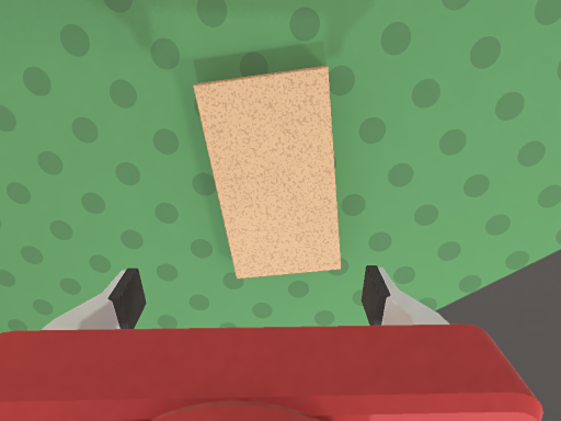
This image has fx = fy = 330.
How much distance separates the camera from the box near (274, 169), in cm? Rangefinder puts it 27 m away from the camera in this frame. Roughly 26.9 cm. The 27 m figure must have the wrong number or unit.
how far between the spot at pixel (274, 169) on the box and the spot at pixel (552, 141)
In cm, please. About 23.3 cm, straight-line.
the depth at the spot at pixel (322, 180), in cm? Depth: 27.1 cm.
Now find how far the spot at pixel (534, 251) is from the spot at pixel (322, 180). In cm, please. The distance is about 22.6 cm.
